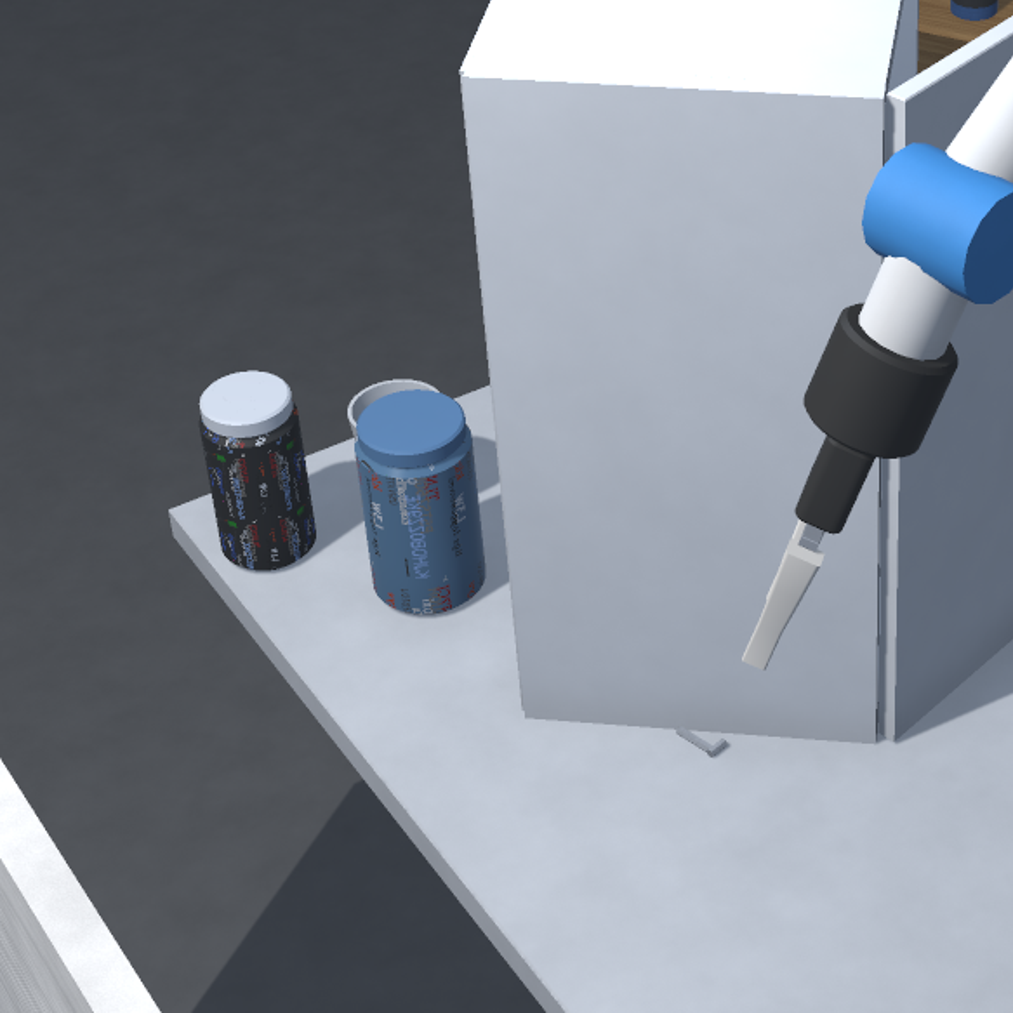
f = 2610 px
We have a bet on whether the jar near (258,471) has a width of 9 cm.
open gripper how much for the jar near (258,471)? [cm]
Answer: 7 cm
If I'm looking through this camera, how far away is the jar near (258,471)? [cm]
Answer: 188 cm
